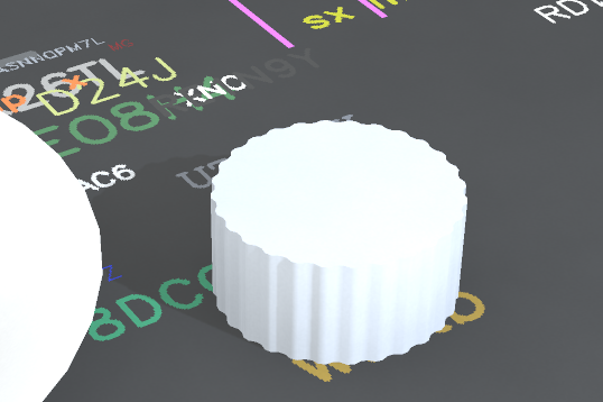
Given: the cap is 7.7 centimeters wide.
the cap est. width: 7.7 centimeters
